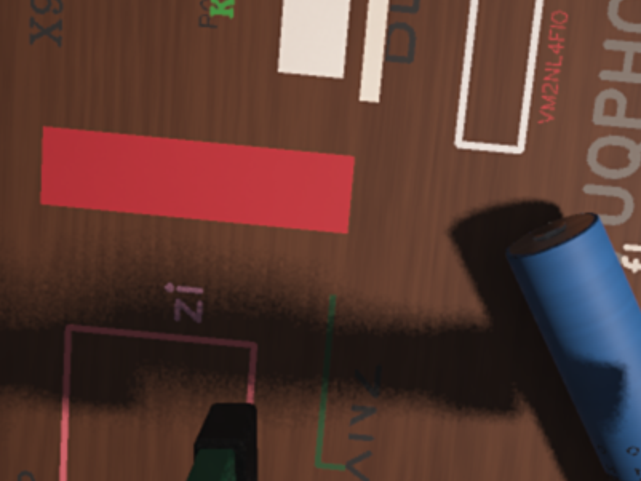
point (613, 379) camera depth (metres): 0.148
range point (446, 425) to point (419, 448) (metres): 0.008
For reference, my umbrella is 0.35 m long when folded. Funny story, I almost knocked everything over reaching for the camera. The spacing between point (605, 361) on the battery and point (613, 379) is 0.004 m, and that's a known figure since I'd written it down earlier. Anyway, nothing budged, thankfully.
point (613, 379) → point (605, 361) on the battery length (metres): 0.004
